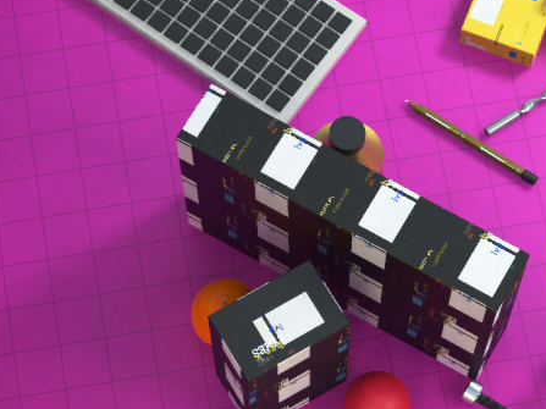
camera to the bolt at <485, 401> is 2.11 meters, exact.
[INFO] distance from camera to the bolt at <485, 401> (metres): 2.11
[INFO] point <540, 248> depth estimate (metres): 2.19
